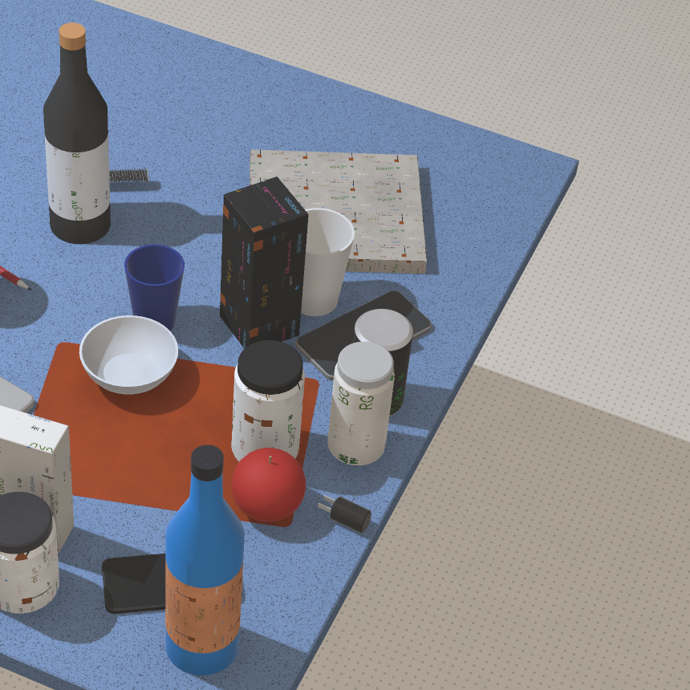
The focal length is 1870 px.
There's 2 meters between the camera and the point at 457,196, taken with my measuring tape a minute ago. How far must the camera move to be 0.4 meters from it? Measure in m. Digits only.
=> 1.6
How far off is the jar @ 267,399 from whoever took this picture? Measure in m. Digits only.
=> 1.64
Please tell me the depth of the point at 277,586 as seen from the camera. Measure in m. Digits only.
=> 1.63
